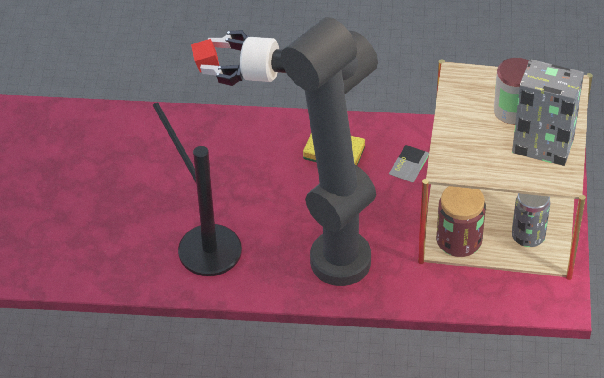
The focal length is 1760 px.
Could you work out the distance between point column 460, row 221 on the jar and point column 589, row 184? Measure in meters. 1.17 metres
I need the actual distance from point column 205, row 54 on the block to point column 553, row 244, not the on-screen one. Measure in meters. 0.76 metres
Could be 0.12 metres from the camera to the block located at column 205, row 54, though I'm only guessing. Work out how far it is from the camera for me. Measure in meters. 3.24 metres
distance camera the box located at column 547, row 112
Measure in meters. 3.12 metres
